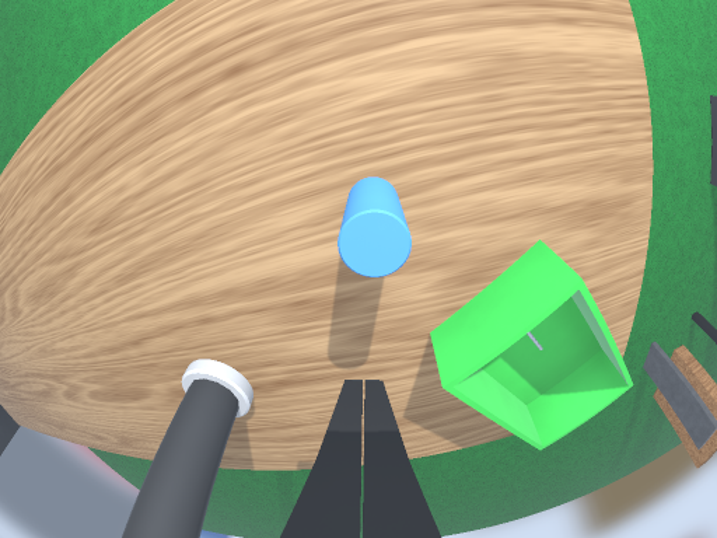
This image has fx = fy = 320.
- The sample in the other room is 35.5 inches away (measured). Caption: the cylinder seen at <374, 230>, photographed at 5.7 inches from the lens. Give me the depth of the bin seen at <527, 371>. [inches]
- 11.4 inches
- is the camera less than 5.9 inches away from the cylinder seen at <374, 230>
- yes
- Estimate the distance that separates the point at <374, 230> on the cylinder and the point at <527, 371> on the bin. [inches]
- 10.1 inches
